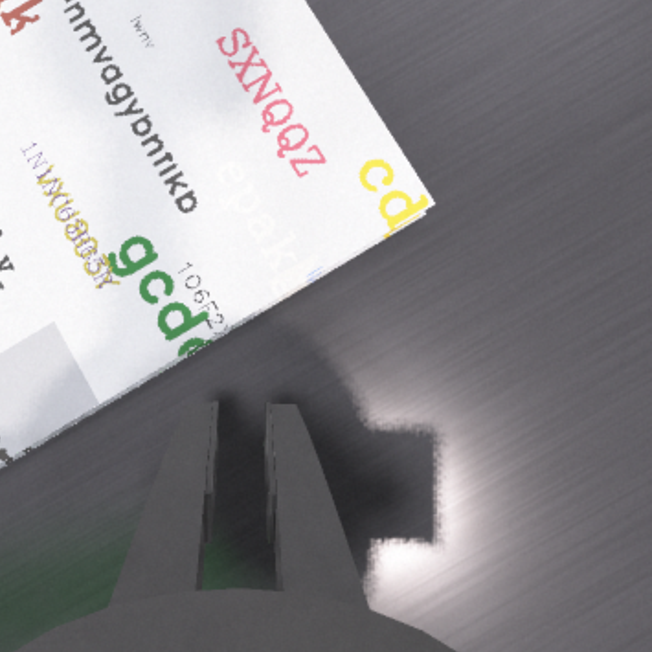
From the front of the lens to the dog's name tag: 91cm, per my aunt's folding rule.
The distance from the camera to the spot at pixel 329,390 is 21cm.
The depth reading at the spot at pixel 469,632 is 21cm.
